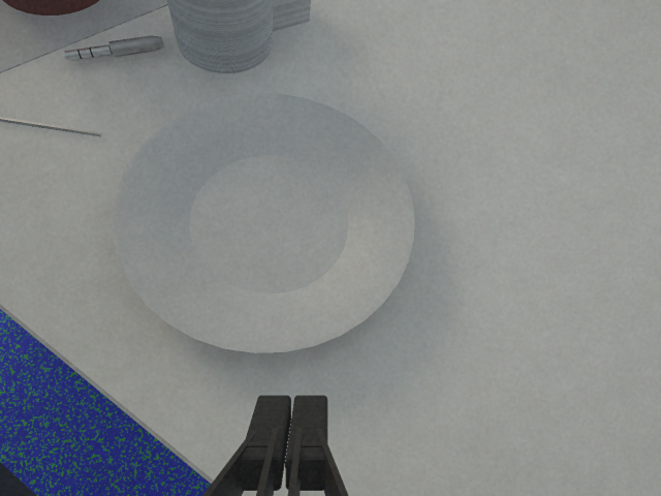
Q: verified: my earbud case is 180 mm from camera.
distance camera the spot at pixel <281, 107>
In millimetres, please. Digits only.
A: 284
